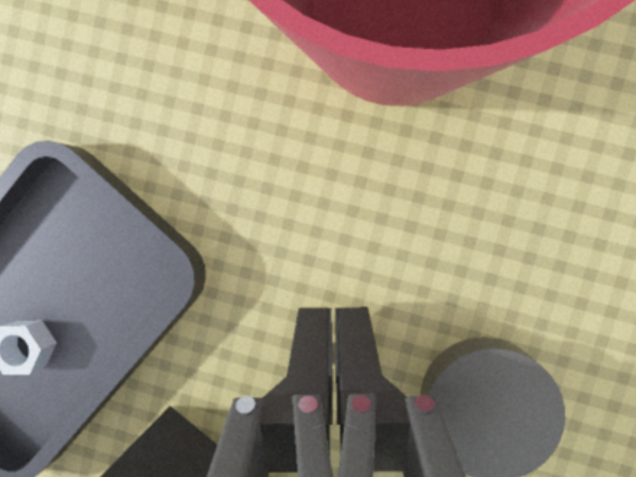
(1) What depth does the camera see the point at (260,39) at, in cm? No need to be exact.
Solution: Somewhere near 15 cm.
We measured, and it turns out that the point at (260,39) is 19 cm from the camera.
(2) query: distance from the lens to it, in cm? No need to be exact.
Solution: The camera is 19 cm from the point at (260,39).
